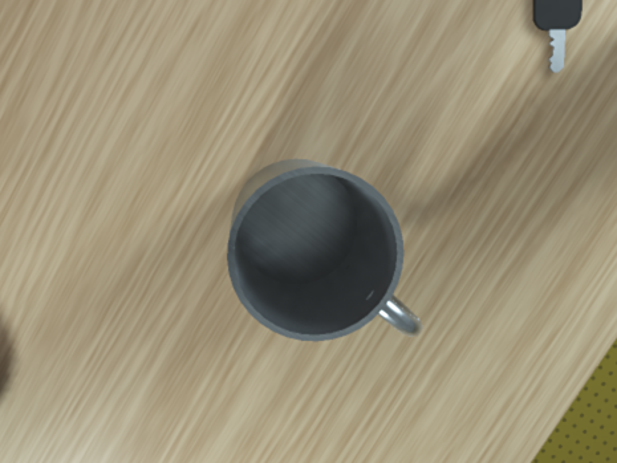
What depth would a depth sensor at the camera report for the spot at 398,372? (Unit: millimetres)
423
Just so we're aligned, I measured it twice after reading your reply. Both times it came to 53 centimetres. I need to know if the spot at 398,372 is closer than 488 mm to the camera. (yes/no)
no
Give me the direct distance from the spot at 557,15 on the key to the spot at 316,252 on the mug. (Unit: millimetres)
241
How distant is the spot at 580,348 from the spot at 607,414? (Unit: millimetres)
1174
